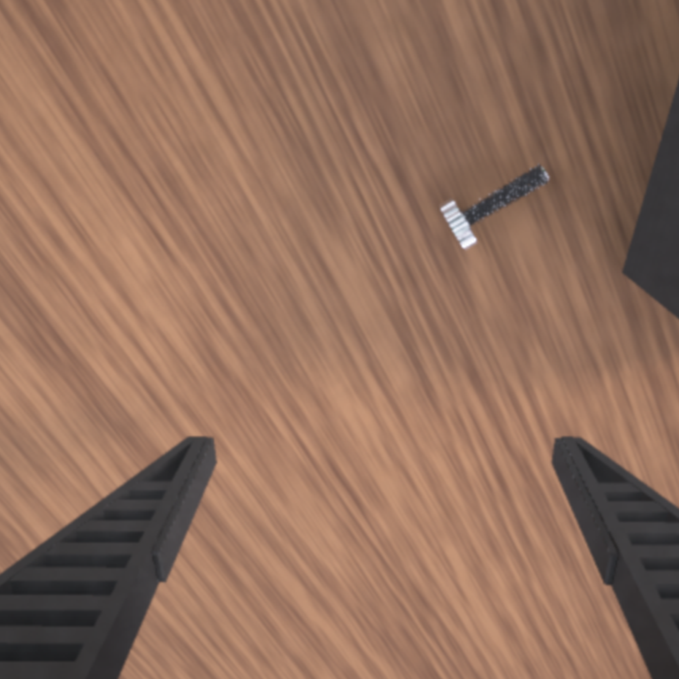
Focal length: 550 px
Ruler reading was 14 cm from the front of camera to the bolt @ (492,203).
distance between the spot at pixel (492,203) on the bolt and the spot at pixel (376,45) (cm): 5
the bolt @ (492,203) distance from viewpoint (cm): 14
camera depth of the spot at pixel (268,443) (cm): 19.1
